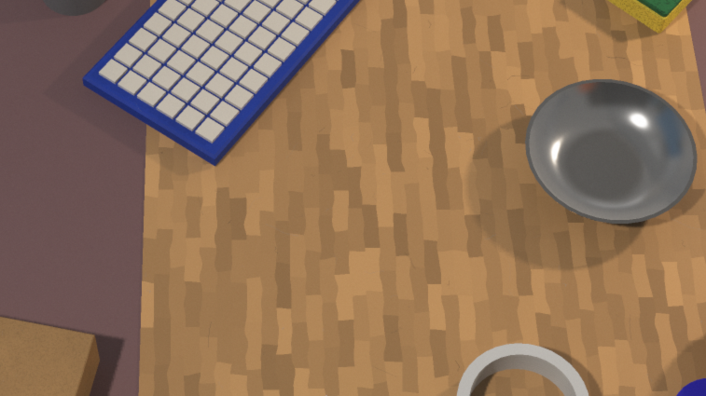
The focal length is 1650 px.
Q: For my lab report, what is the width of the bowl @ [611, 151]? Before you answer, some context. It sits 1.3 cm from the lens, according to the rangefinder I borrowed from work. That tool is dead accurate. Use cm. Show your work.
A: 1.3 cm can't be right, so I'll go by the picture.
Depth ≈ 125.6 cm
Opposite edges: (526, 151), (696, 151)
Size in the image = 696 - 526 = 170 px
True size = depth · size in the image / focal length = 125.6 · 170 / 1650 = 12.9 cm
